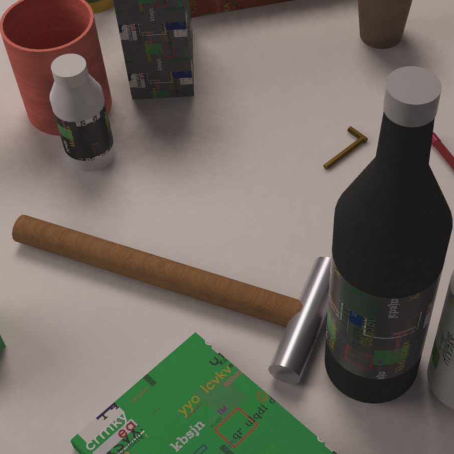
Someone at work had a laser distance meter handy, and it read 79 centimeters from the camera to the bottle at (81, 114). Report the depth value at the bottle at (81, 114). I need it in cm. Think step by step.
Distance ≈ 79.0 cm (as stated)
No estimate is needed, so the answer is 79.0 cm.
